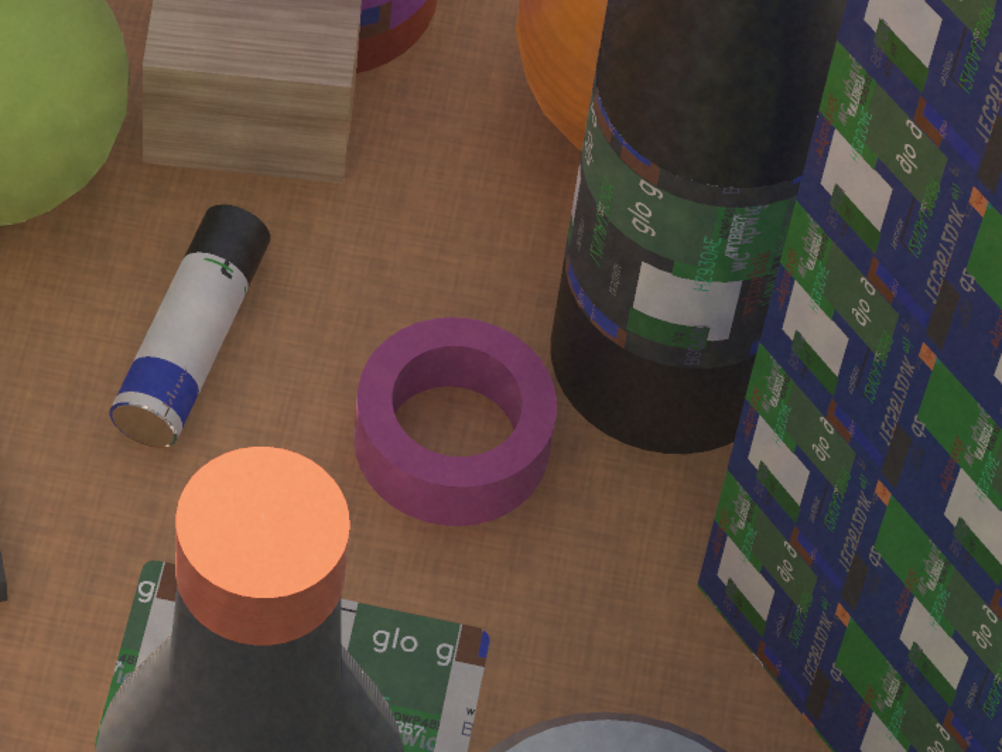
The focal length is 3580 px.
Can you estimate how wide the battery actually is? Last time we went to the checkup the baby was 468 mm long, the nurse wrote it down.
About 18 mm
